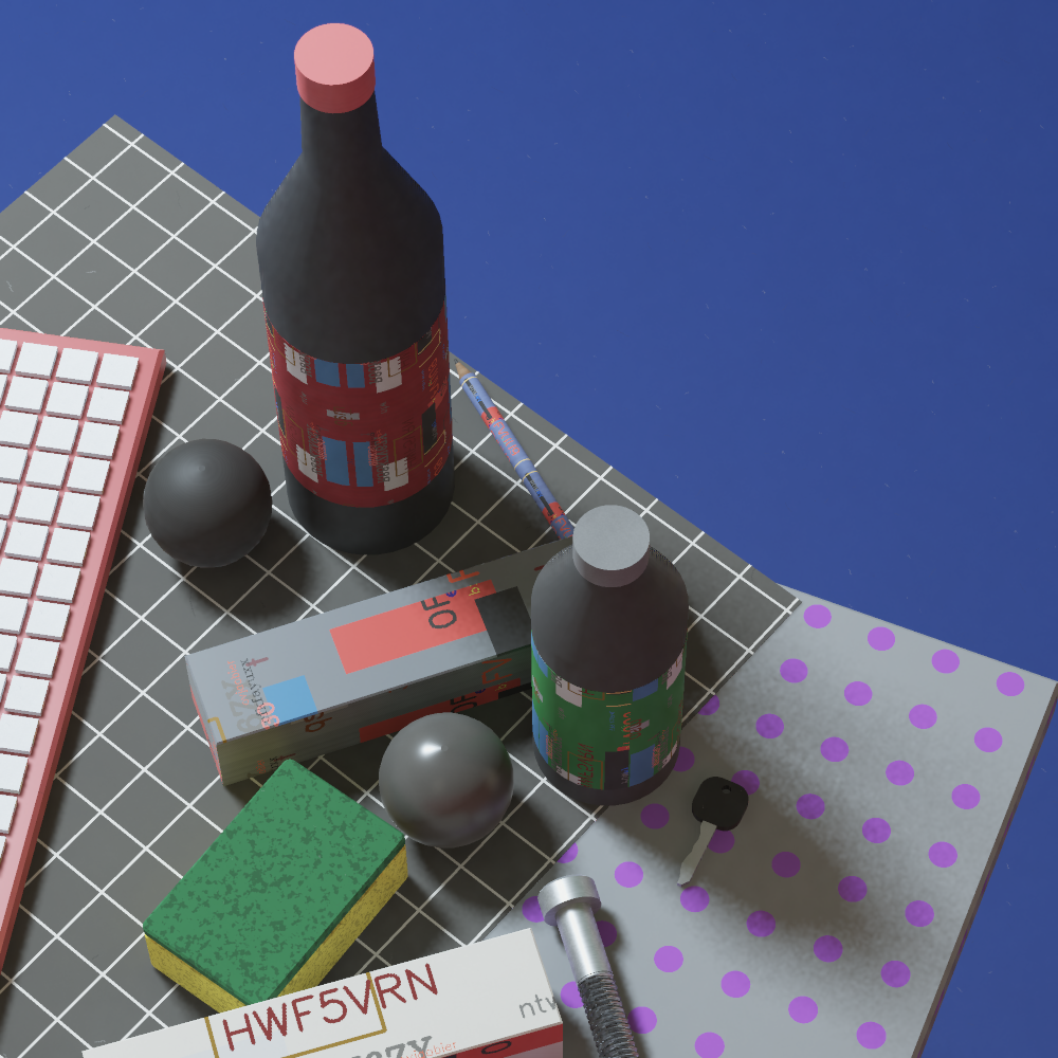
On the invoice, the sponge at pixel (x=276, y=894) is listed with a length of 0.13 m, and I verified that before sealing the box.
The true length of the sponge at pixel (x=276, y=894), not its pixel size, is 0.13 m.
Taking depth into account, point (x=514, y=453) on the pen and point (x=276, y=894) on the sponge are 0.32 m apart.
